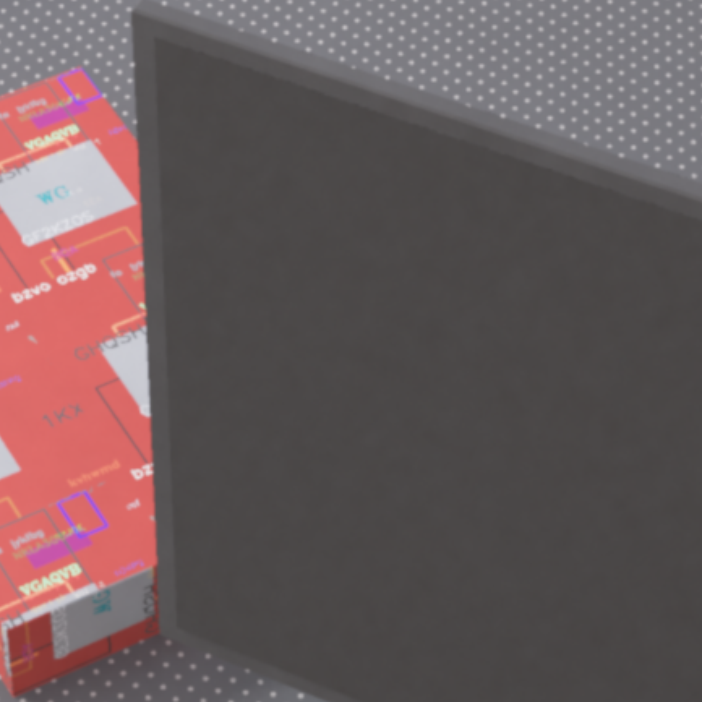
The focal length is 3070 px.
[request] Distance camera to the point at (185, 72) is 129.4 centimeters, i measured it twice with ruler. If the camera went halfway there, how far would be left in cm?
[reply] 64.7 centimeters
